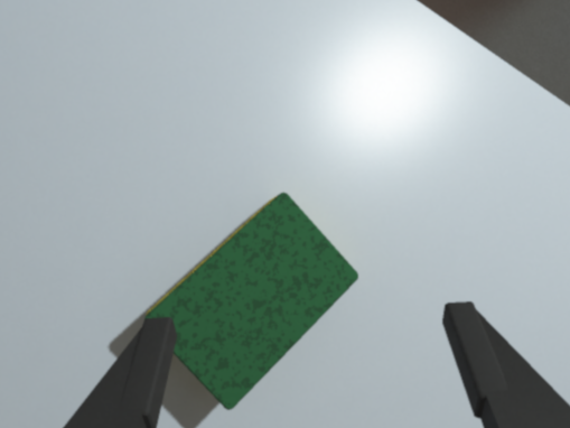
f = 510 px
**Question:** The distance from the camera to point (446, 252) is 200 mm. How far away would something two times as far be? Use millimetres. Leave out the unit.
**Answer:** 400

